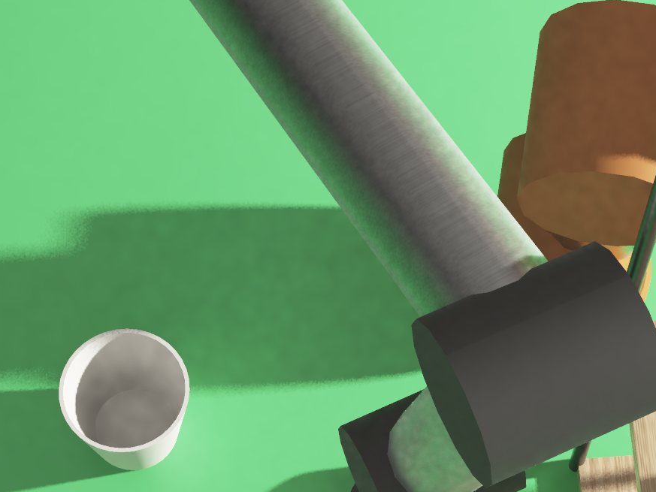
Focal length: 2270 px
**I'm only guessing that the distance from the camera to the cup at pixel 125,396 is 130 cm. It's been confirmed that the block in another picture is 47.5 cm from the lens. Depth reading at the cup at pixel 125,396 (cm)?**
167.6 centimeters.

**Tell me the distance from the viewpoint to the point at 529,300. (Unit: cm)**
104.5 centimeters.

